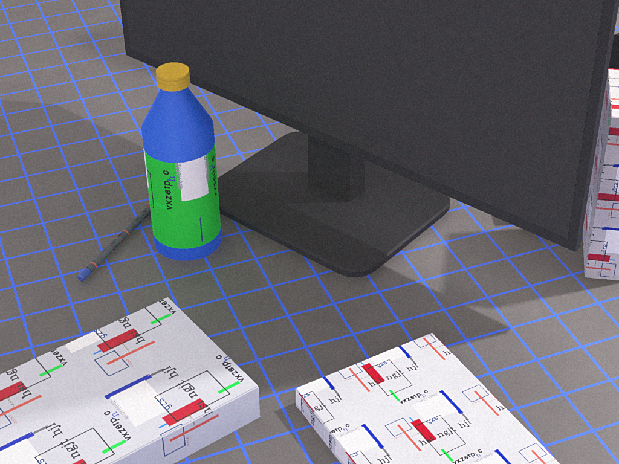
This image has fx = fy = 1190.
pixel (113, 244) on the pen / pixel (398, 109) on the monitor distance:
12.3 inches
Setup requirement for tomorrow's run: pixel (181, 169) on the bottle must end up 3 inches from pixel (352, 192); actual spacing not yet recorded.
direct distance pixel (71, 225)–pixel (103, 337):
8.7 inches
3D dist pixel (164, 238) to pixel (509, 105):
14.2 inches
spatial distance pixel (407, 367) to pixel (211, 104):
20 inches
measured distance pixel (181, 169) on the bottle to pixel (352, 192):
7.9 inches
